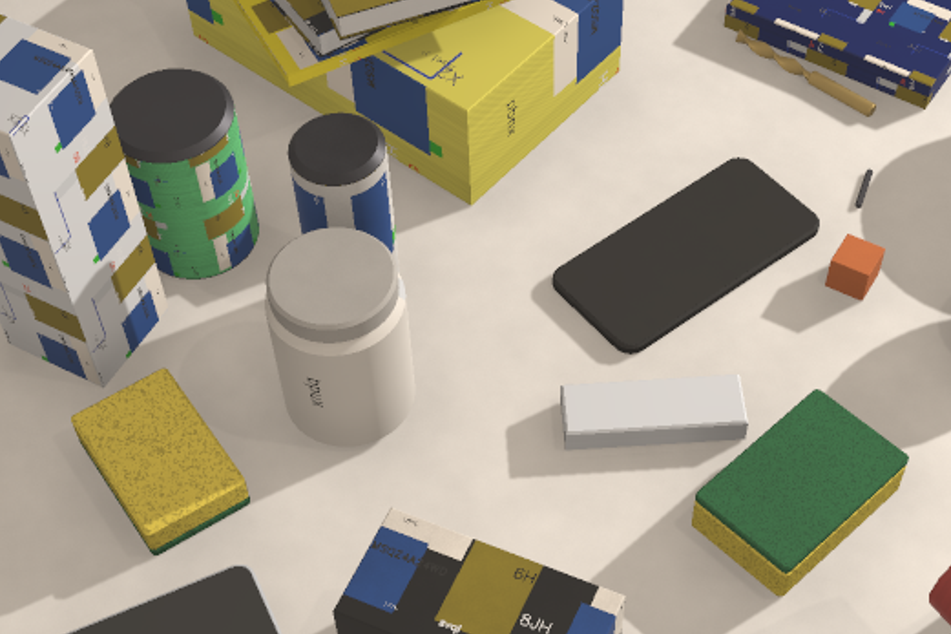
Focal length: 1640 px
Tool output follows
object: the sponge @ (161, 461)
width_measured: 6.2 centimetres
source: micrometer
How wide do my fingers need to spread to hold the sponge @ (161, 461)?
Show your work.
Physical span = 6.2 cm (from the question)
No estimate is needed, so the answer is 6.2 cm.
